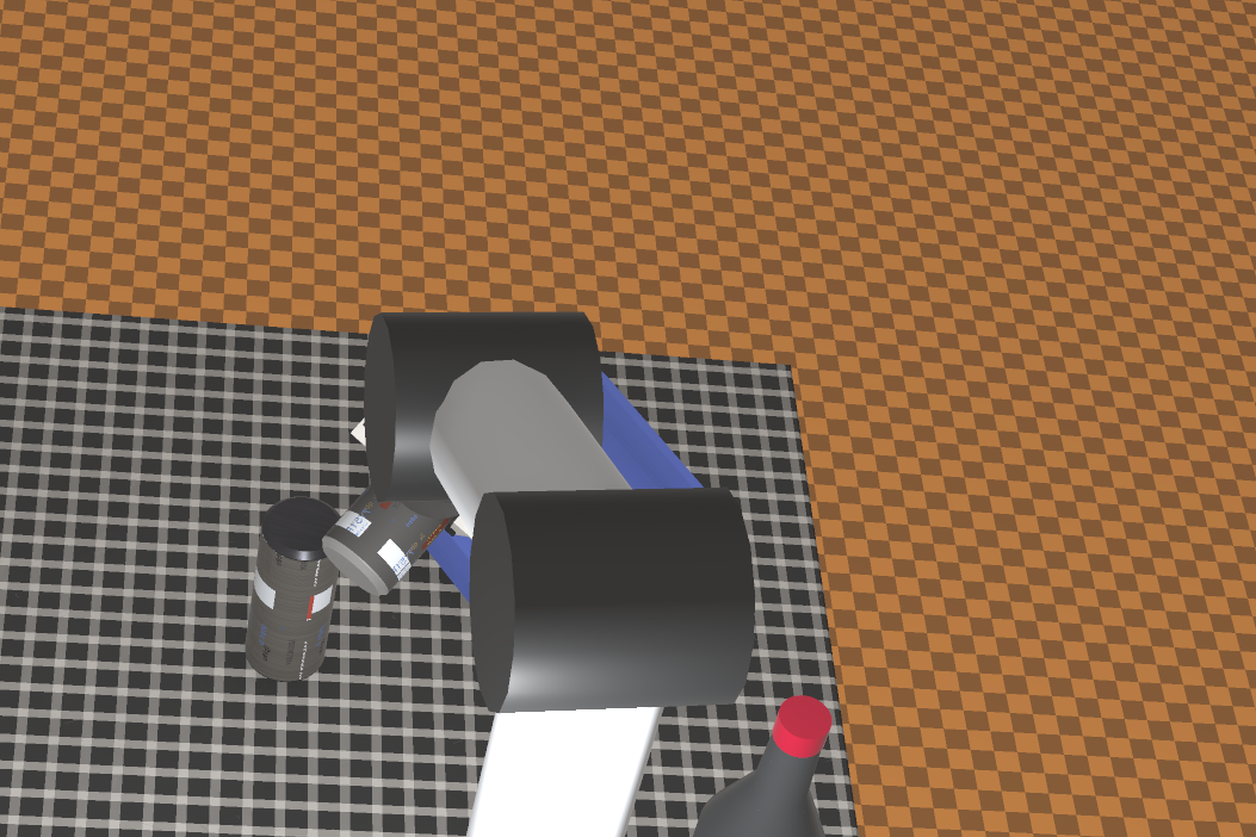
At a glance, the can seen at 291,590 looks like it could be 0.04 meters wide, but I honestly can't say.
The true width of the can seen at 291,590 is 0.05 meters.
